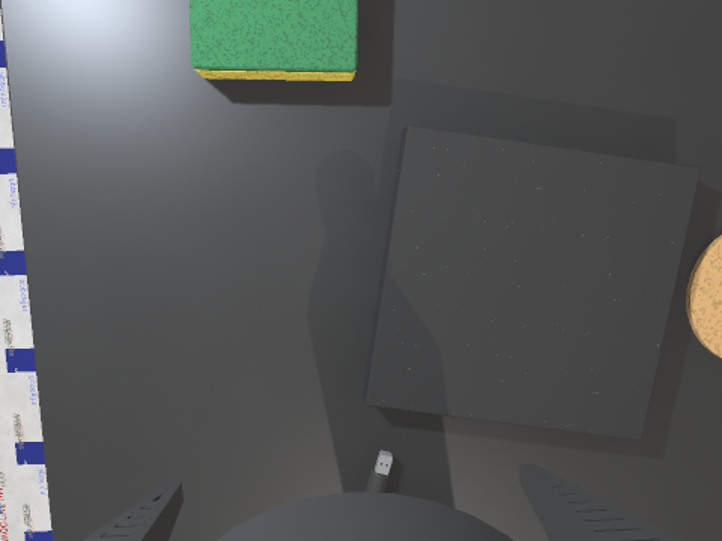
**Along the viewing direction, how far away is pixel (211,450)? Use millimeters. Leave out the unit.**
340

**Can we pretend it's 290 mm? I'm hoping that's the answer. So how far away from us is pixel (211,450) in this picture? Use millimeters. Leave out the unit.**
340

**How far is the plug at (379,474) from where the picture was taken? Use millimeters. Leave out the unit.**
339

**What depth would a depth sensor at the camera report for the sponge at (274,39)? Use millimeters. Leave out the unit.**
285

